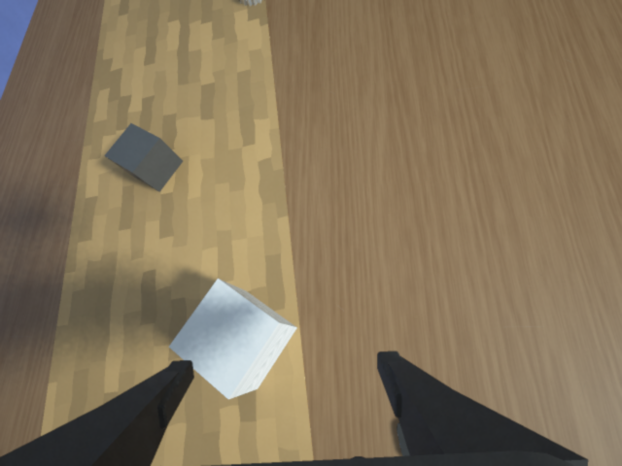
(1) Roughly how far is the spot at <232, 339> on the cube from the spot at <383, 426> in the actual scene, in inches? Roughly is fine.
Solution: It comes to 5 inches.
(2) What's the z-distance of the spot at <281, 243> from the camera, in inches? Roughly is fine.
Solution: The depth is 11 inches.
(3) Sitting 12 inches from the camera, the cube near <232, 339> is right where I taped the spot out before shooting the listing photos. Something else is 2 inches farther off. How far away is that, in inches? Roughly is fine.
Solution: That comes to 14 inches.
